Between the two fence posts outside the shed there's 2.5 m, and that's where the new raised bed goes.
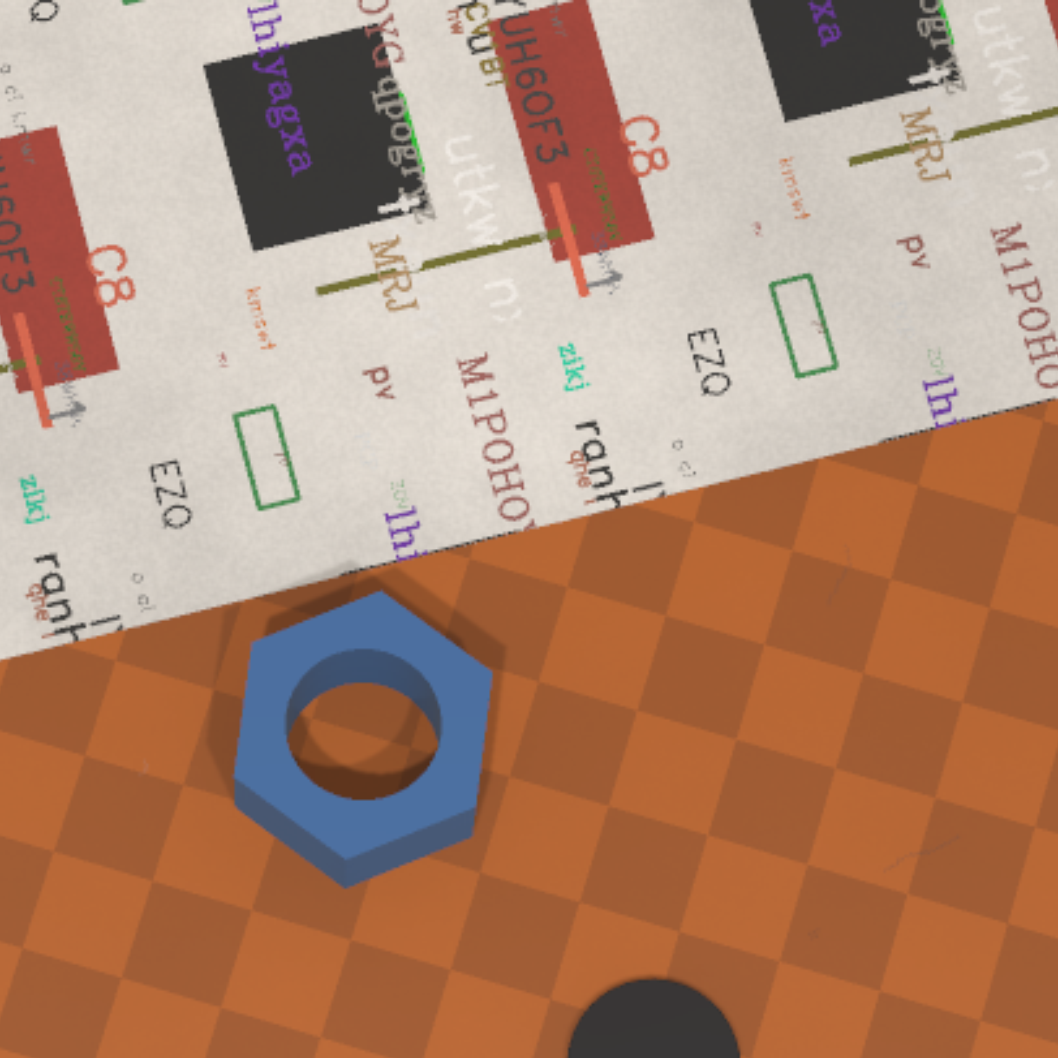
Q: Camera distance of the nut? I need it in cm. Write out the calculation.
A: Actual size ≈ 3.2 cm
Opposite edges: (240, 724), (481, 754)
Size in the image = √((481 − 240)² + (754 − 724)²) = 243 px
Focal length ≈ 5650 px
Distance = focal length × actual size ÷ size in the image = 5650 × 3.2 ÷ 243 = 74.4 cm
